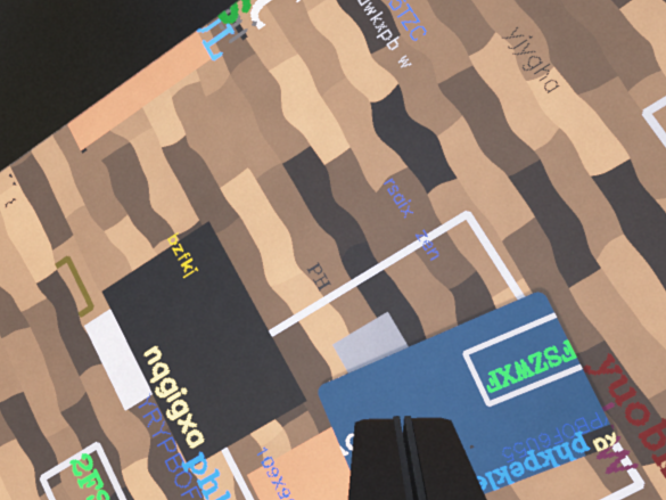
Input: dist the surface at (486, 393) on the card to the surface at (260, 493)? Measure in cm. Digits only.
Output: 8.9
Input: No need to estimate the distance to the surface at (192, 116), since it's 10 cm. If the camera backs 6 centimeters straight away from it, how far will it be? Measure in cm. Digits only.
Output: 16
